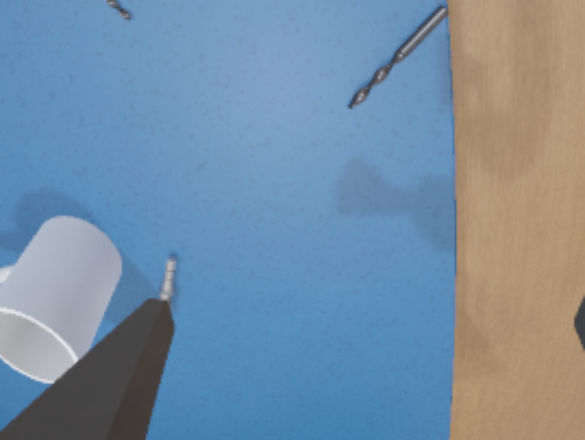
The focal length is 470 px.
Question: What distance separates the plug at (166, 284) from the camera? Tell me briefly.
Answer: That's 12.7 inches.

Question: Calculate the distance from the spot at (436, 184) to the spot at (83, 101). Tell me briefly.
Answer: I get 8.6 inches.

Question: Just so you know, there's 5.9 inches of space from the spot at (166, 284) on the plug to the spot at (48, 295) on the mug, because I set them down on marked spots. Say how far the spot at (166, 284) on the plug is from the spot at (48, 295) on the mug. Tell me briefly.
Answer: It comes to 5.9 inches.

